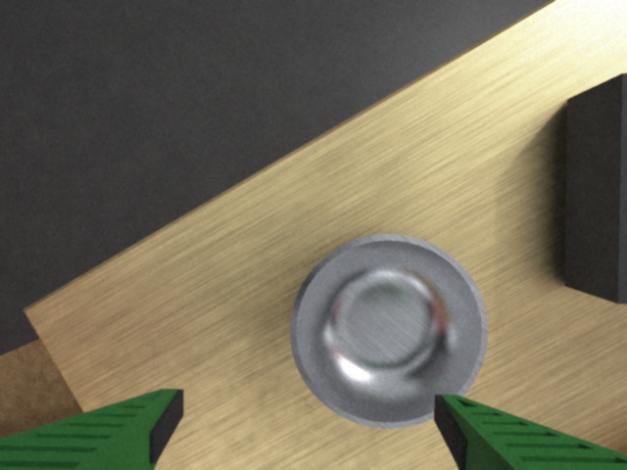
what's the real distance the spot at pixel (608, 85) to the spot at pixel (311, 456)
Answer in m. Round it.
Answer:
0.23 m.
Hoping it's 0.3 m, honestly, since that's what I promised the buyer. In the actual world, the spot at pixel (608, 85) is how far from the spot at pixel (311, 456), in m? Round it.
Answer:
0.23 m.
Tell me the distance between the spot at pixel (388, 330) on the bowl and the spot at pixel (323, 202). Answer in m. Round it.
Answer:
0.07 m.
